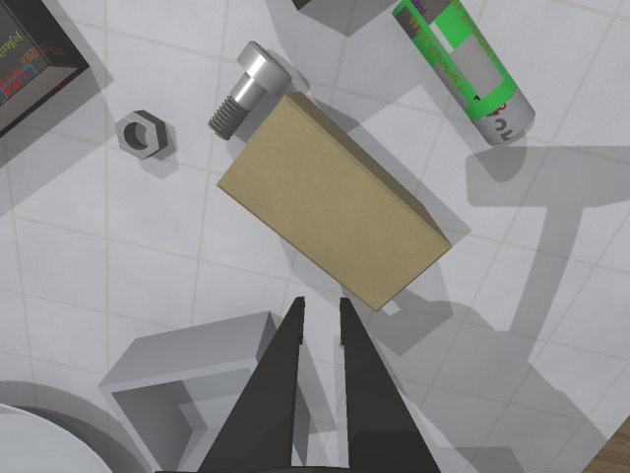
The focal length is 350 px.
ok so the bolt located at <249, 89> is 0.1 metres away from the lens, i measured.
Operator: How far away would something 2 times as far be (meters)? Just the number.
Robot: 0.2
